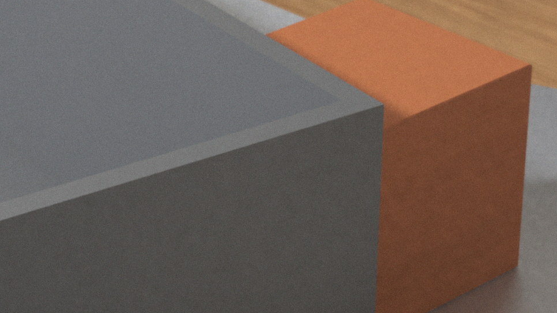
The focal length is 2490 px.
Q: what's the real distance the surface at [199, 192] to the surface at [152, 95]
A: approx. 3.8 inches
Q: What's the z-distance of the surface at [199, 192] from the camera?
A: approx. 21.1 inches
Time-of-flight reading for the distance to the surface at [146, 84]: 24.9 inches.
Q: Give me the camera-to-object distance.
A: 24.9 inches
